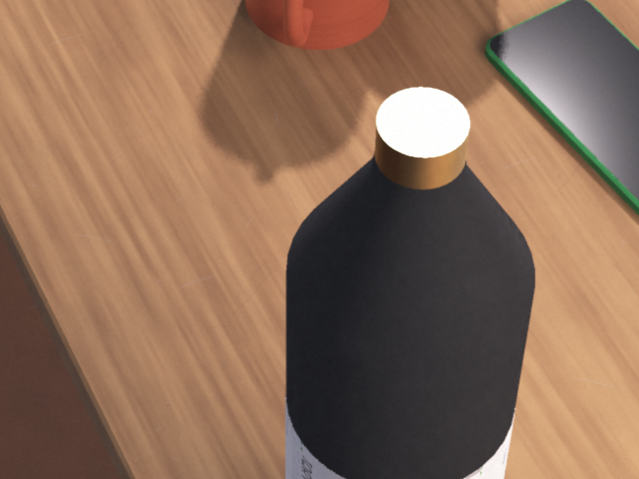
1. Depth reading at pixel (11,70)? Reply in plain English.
The camera is 107.6 centimetres from pixel (11,70).
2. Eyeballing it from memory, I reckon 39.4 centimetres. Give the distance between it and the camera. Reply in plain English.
I'd estimate 107.6 centimetres.
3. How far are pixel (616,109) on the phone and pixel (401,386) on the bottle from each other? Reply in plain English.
Just about 41.1 centimetres.
